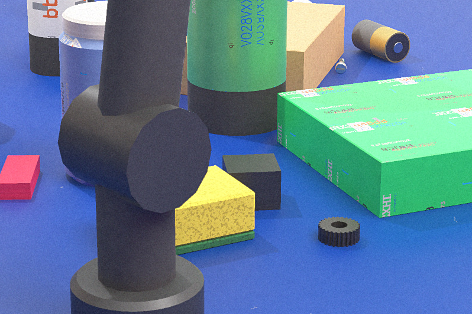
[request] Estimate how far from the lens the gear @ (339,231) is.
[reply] 885mm
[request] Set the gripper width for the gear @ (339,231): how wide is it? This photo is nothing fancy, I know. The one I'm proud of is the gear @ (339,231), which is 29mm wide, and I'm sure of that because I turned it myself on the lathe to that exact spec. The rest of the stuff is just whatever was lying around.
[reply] 29mm
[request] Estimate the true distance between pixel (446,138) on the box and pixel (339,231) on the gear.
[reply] 138mm
